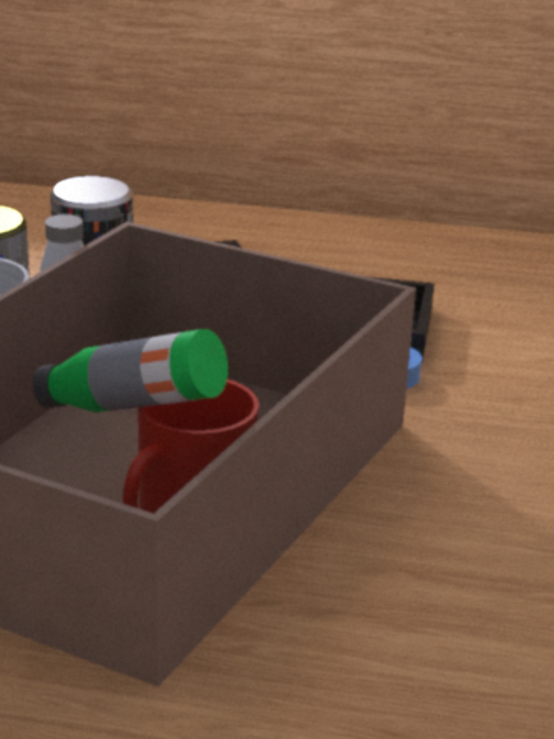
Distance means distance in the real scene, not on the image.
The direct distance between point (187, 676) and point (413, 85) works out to 86.9 centimeters.
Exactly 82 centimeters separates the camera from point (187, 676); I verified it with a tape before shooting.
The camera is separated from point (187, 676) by 82 centimeters.
